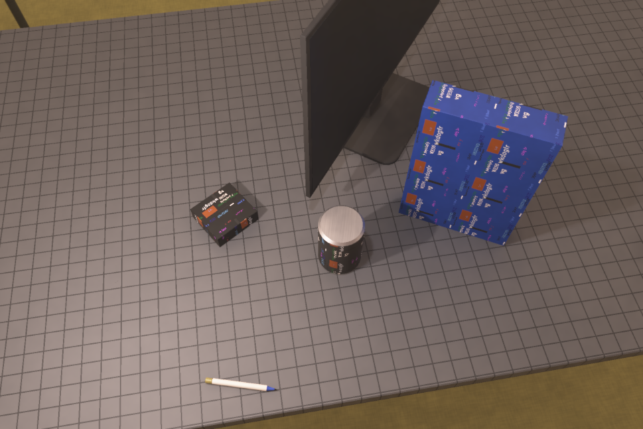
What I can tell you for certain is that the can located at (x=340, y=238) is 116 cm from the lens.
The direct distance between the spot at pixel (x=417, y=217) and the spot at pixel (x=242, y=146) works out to 47.6 cm.
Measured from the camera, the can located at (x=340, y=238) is 116 cm away.
